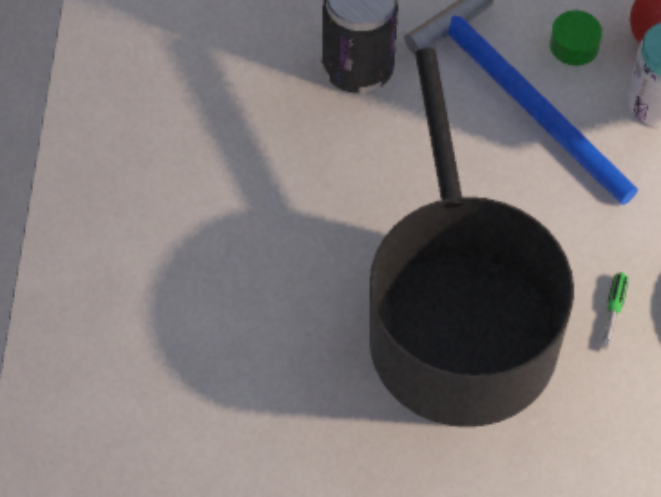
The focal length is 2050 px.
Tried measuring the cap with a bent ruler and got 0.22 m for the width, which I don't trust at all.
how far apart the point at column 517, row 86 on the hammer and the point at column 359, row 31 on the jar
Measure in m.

Approximately 0.2 meters.

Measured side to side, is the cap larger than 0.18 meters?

No.

